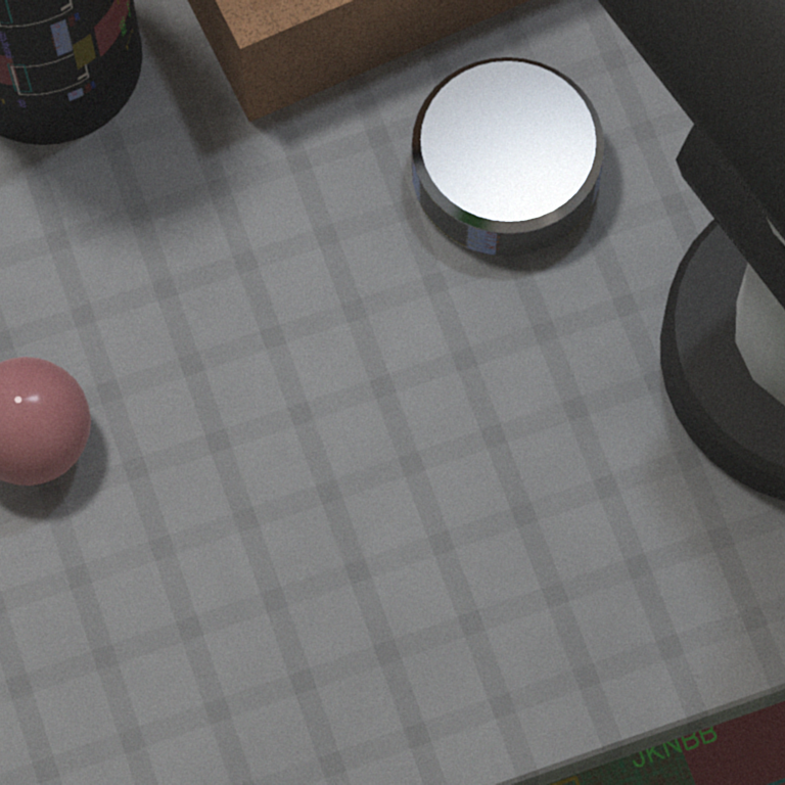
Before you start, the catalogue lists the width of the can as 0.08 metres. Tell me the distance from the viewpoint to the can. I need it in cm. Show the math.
True size = 8.0 cm (given)
Edge pixels: (412, 156), (602, 156)
Size in the image = 602 − 412 = 190 px
Focal length ≈ 2930 px
Distance from the camera = focal length × true size / size in the image = 2930 × 8.0 / 190 = 123.4 cm
